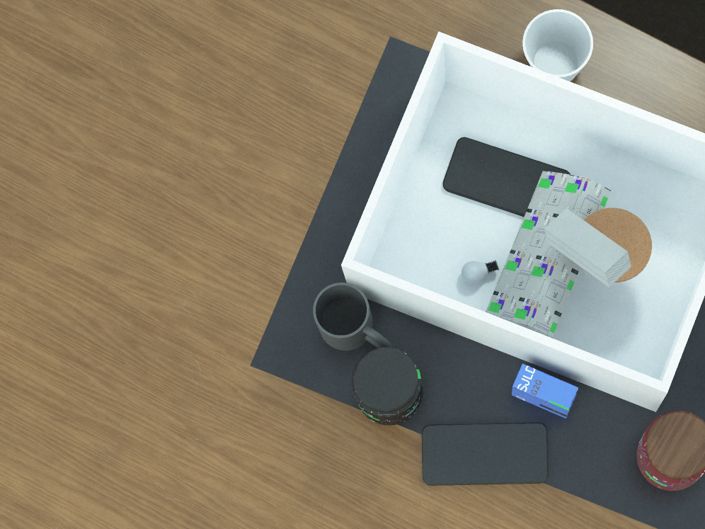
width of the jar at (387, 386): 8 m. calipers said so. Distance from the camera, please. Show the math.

8 m can't be right, so I'll go by the picture.
Real size ≈ 7.9 cm
Edge pixels: (354, 397), (419, 375)
Apparent size = √((419 − 354)² + (397 − 375)²) = 69 px
Focal length ≈ 2240 px
Distance = focal length × real size / apparent size = 2240 × 7.9 / 69 = 256.5 cm
